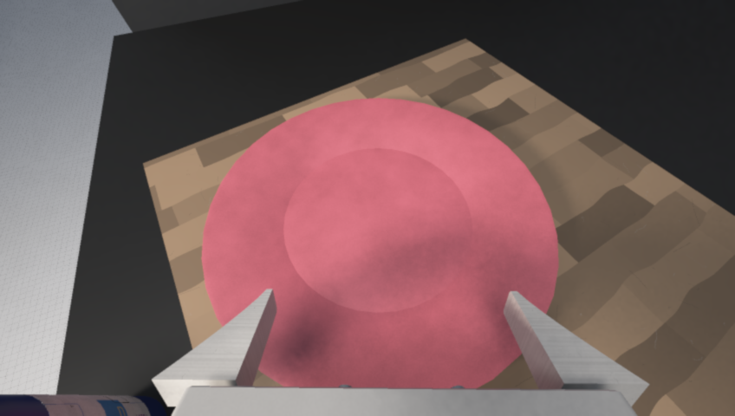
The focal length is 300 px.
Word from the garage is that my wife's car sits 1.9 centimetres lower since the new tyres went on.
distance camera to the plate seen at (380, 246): 22.1 centimetres.
